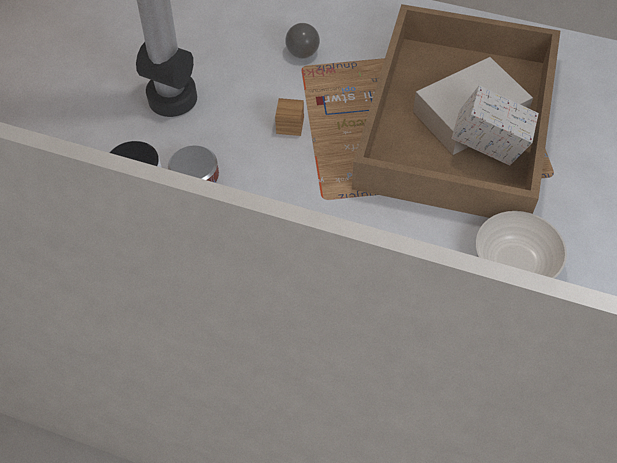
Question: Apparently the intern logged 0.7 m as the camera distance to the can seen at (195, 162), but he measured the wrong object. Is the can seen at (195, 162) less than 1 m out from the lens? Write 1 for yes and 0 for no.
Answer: 0

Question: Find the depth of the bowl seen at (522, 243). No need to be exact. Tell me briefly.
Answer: Close to 1.3 m.

